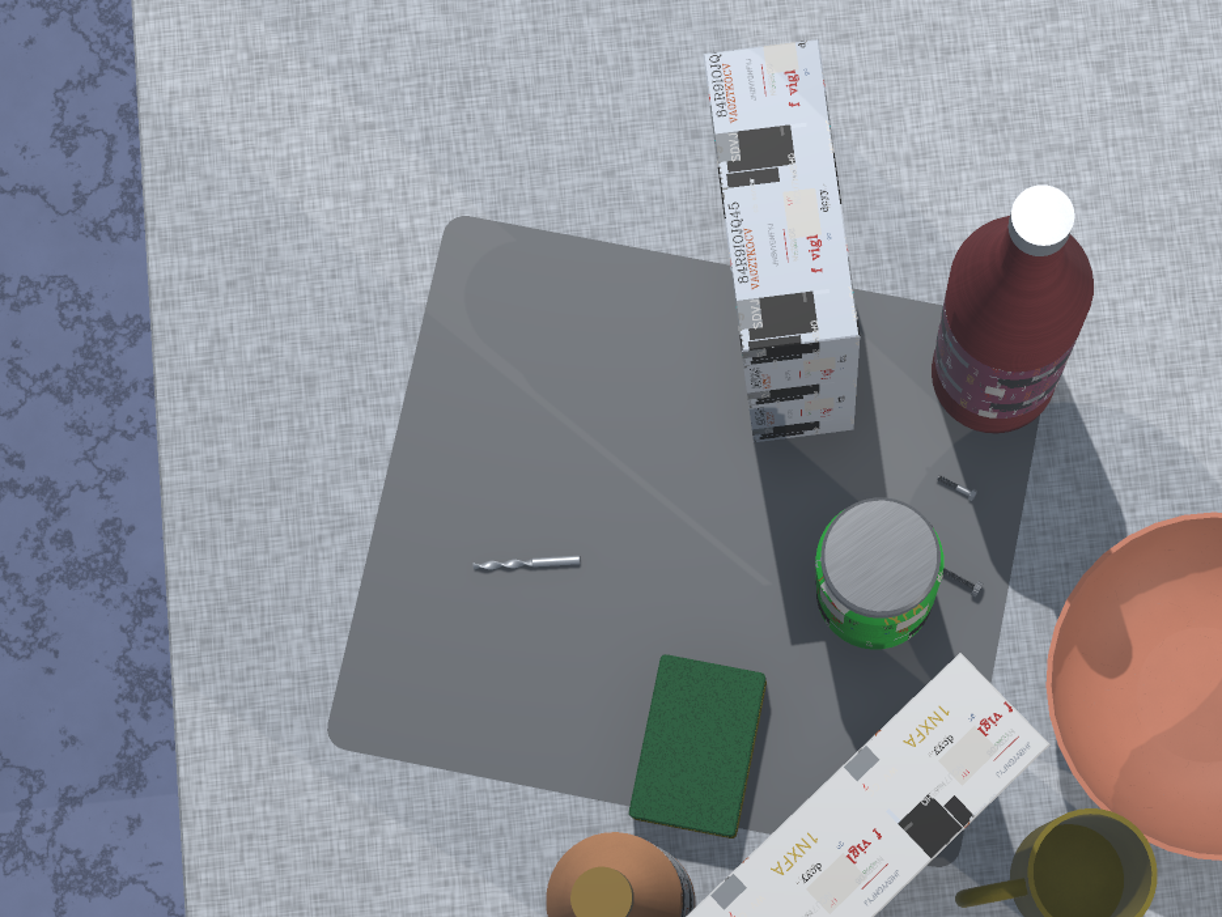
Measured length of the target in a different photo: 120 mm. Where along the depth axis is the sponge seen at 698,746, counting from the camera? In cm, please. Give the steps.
Physical size ≈ 9.6 cm
Edges: (681, 829), (714, 663)
Size in pixels = √((714 − 681)² + (829 − 663)²) = 169 px
Focal length ≈ 2250 px
Depth = focal length × physical size ÷ size in pixels = 2250 × 9.6 ÷ 169 = 127.8 cm
